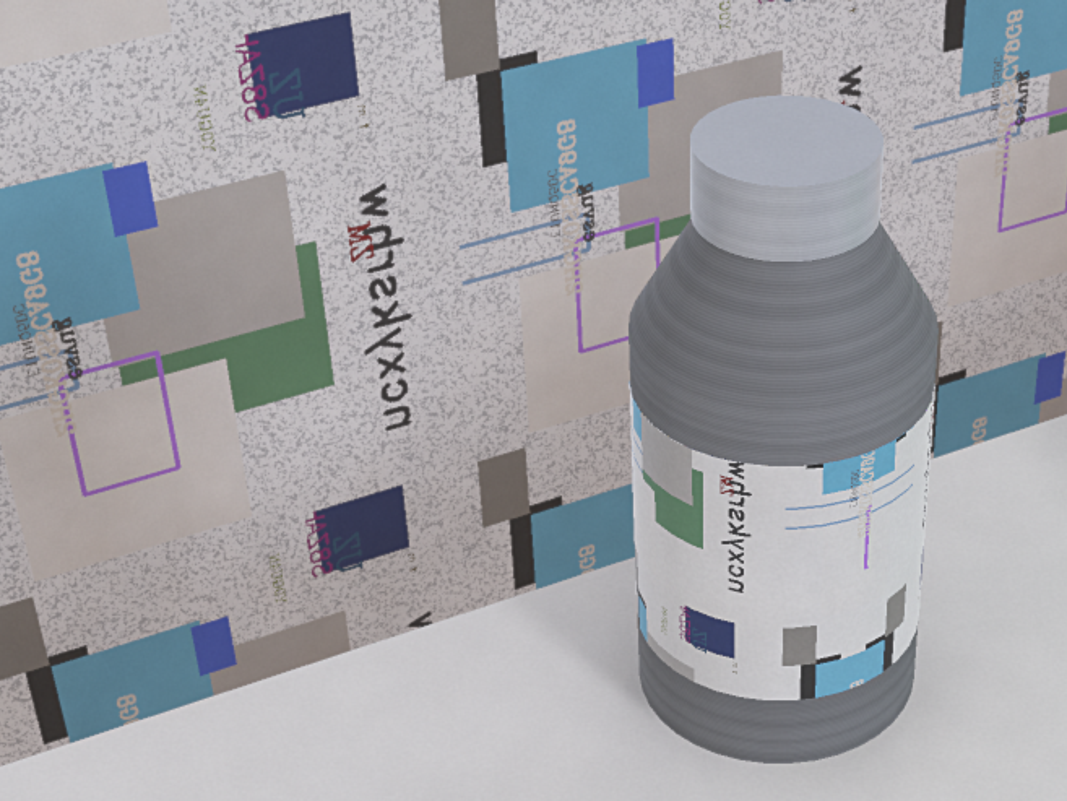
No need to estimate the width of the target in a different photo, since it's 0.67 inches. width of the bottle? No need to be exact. 2 inches.
